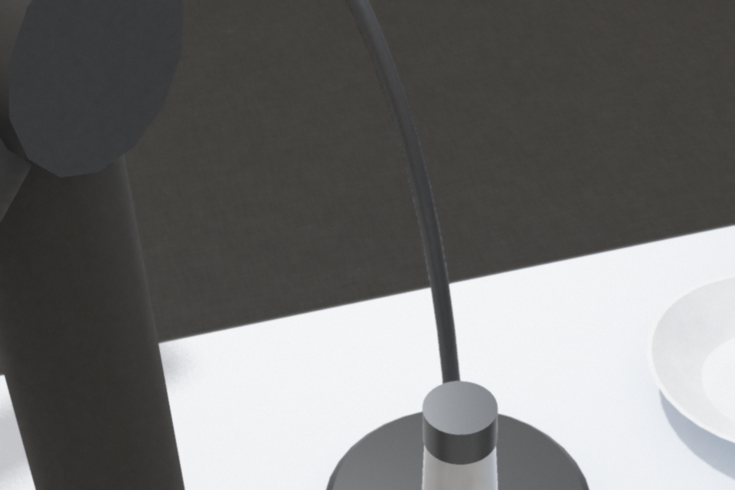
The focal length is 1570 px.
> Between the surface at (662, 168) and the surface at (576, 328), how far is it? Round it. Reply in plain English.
About 1.28 m apart.
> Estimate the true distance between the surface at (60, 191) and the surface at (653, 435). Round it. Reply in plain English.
Roughly 0.56 m.
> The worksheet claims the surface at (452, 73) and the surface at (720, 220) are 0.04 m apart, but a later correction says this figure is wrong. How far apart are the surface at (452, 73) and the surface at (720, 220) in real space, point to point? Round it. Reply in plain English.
I get 0.52 m.
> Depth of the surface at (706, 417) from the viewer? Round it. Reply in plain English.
Looks like 0.91 m.
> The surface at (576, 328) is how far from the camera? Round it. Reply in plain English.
It's roughly 1 m from the lens.
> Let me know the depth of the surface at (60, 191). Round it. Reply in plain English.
The surface at (60, 191) sits about 0.43 m away.
